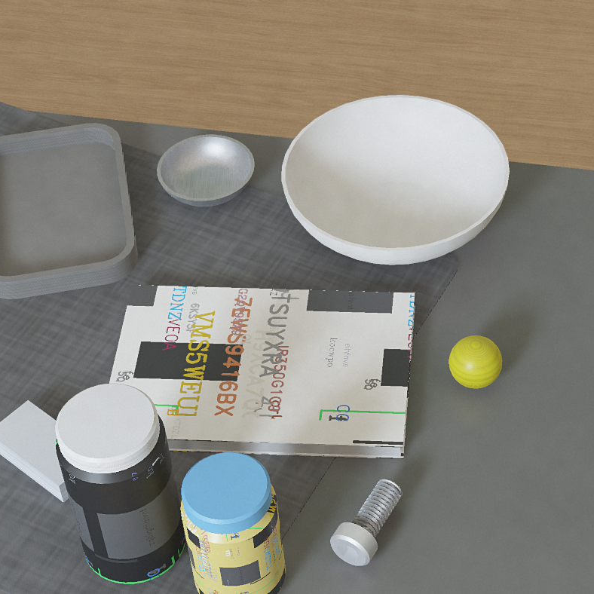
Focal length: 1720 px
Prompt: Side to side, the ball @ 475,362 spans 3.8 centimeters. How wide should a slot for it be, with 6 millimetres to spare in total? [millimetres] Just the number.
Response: 44

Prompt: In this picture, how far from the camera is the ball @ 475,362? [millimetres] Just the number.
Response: 1251

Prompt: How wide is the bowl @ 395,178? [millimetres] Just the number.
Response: 180

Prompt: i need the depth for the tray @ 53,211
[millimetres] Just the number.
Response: 1409

